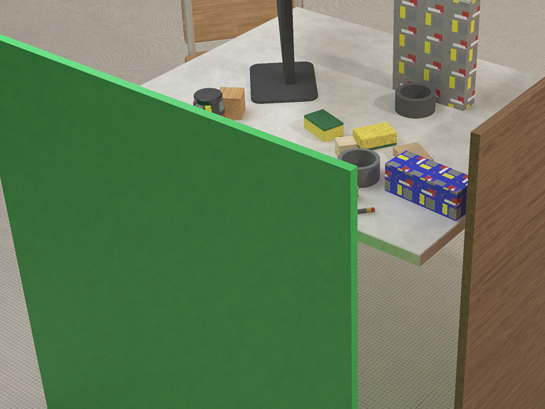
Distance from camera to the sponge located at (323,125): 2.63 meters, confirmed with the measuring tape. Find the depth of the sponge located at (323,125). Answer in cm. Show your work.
Distance from the camera ≈ 263.0 cm (as stated)
Answer: 263.0 cm
